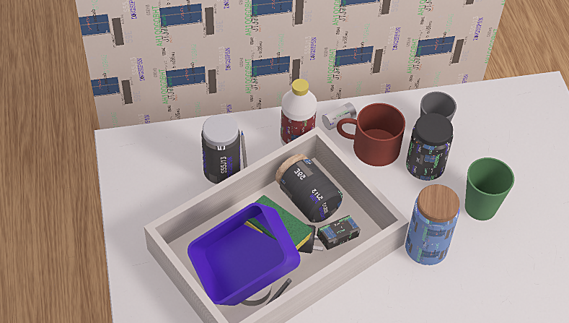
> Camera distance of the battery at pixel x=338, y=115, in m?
1.94m
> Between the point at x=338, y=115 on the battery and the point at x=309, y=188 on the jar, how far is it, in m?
0.22m
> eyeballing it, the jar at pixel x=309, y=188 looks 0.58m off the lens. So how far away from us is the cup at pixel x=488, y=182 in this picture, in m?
1.85m
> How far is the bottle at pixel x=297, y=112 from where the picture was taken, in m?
1.84m
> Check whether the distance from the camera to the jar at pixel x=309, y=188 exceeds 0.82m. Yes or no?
yes
